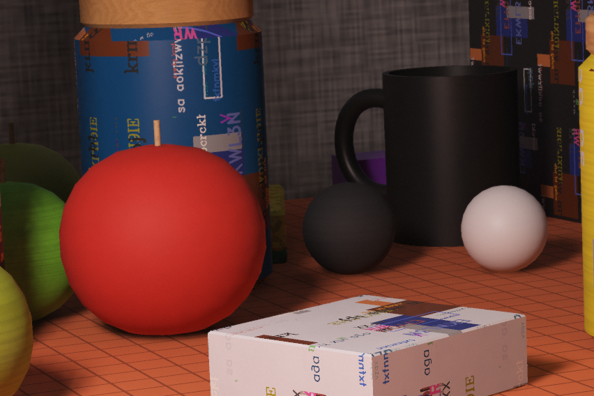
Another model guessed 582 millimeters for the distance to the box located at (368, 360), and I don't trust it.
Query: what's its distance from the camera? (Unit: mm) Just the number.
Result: 724
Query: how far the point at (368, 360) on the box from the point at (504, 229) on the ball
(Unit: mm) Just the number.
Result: 284
